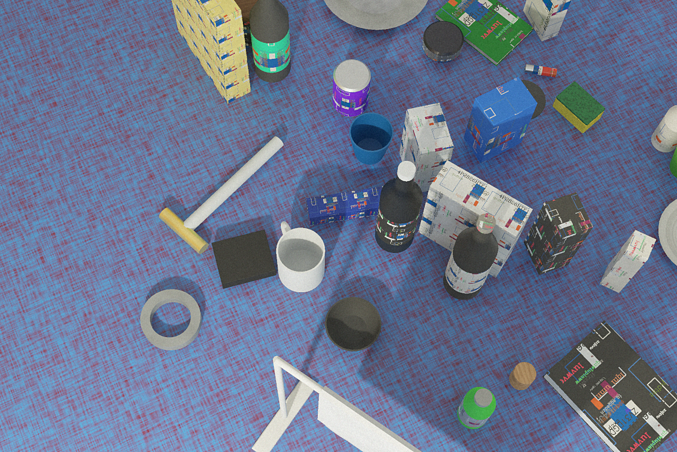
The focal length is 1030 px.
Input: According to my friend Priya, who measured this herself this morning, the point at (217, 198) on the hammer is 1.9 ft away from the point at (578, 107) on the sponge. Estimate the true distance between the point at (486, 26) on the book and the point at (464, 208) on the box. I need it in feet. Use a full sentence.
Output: A string stretched from the point at (486, 26) on the book to the point at (464, 208) on the box would measure 1.4 ft.
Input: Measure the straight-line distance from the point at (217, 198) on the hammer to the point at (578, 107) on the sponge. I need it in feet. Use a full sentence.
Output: Going straight from the point at (217, 198) on the hammer to the point at (578, 107) on the sponge covers 1.9 ft.
